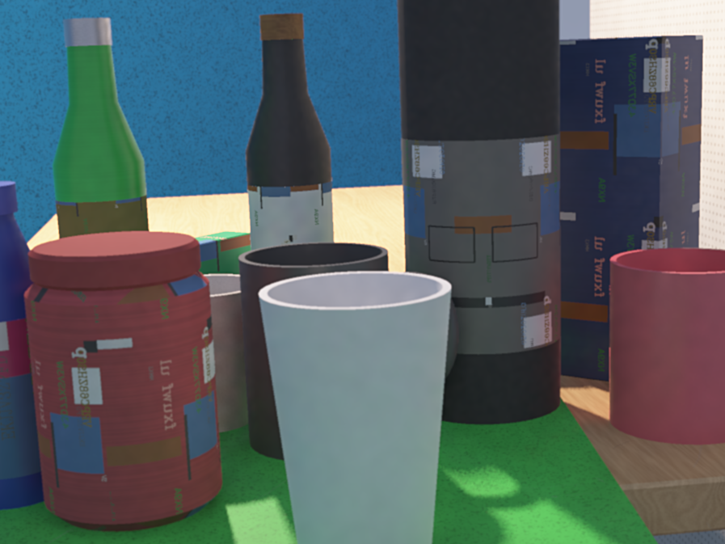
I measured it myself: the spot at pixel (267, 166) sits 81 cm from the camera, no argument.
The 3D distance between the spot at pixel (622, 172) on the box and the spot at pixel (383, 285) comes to 27.4 cm.
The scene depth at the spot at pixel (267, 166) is 81 cm.
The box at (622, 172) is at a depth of 70.1 cm.
